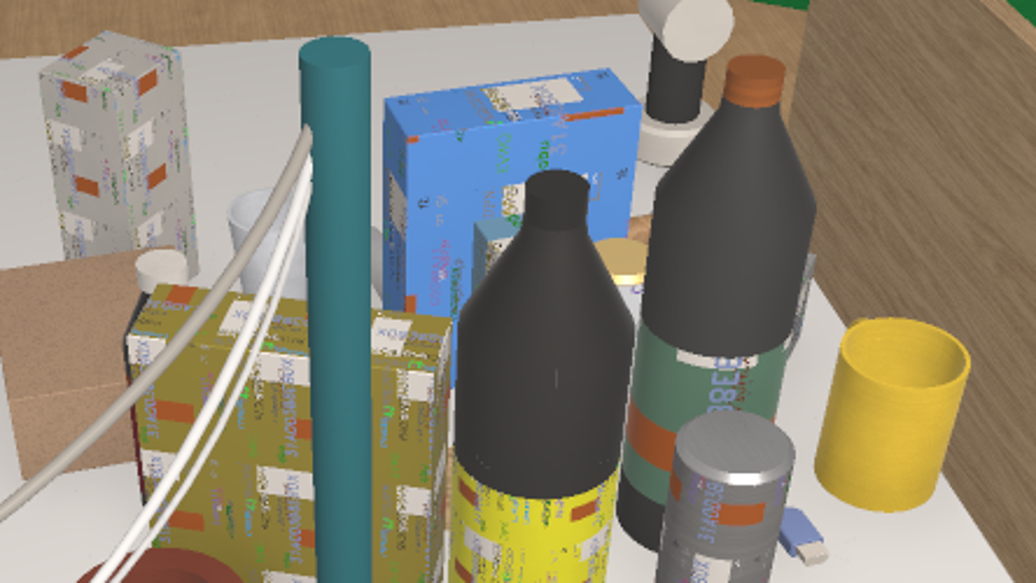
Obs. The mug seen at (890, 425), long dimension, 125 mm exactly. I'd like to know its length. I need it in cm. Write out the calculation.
True span ~ 12.5 cm (your figure)
No estimate is needed, so the answer is 12.5 cm.
